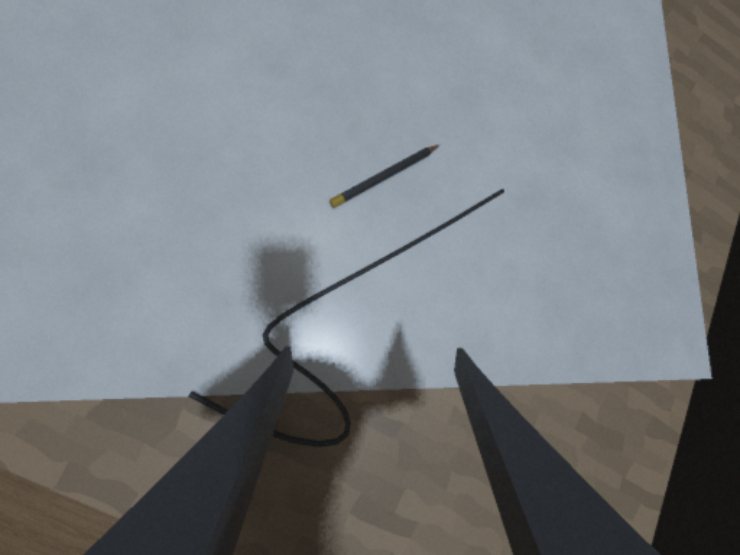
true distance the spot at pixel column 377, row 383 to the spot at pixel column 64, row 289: 8 inches
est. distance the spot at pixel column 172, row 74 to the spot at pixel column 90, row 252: 6 inches
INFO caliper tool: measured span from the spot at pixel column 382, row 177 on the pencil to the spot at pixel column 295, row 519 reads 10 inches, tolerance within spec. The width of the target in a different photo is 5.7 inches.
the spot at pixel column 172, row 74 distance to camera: 10 inches
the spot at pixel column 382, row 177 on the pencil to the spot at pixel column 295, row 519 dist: 10 inches
